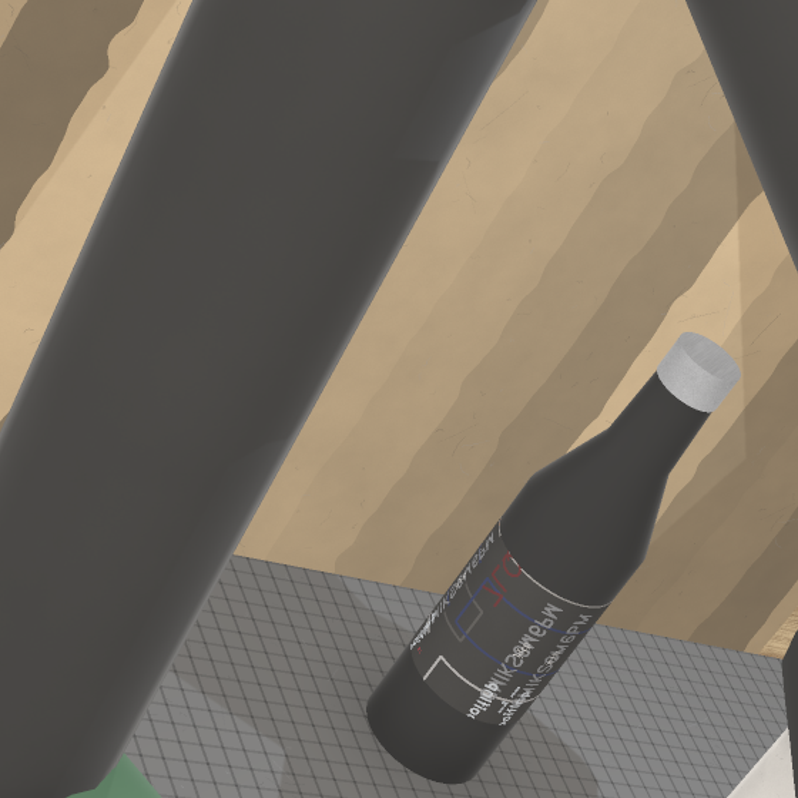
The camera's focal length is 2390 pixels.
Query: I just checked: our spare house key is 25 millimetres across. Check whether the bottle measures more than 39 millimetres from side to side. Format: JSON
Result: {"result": true}
